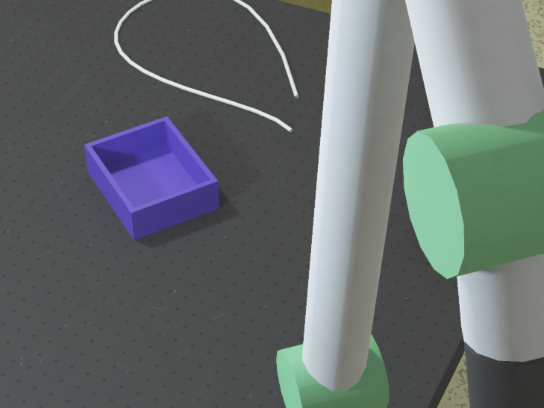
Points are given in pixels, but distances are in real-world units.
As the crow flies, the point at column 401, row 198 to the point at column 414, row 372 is 22.5 cm.
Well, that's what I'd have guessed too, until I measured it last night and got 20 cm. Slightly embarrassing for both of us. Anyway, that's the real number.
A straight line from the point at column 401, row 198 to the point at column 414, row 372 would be 20 cm long.
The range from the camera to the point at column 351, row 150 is 65.5 cm.
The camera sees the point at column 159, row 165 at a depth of 120.1 cm.
